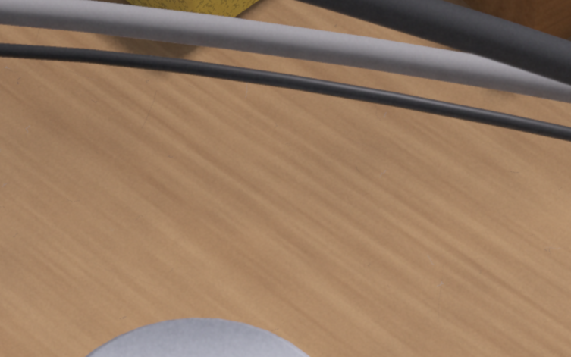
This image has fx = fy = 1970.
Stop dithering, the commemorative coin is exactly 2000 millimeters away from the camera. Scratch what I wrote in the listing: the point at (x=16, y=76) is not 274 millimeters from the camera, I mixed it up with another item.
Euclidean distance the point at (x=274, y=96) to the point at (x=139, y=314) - 95 millimeters
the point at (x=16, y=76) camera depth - 629 millimeters
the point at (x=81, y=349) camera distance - 556 millimeters
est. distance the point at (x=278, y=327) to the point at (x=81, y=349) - 56 millimeters
